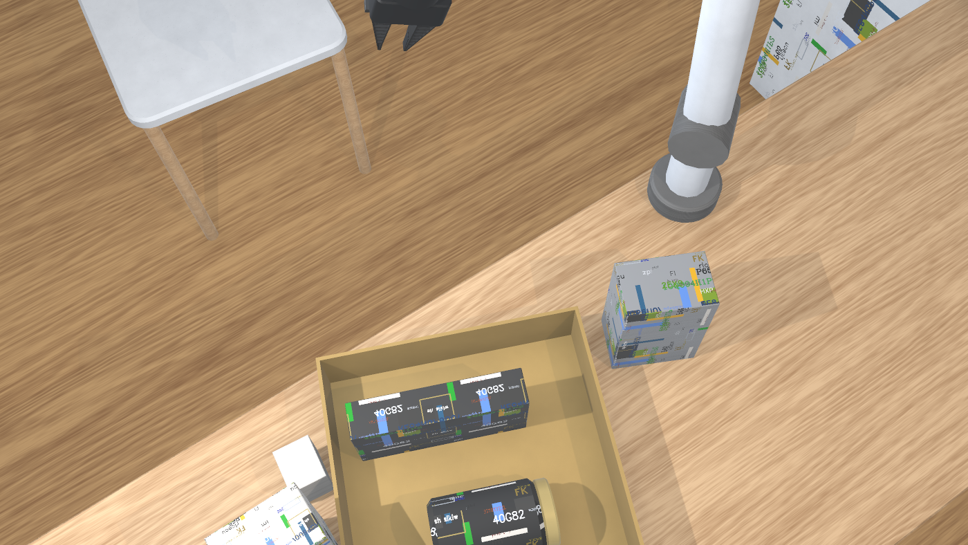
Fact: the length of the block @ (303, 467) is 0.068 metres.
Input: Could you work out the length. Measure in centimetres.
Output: 6.8 centimeters.
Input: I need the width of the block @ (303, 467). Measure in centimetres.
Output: 4.4 centimeters.
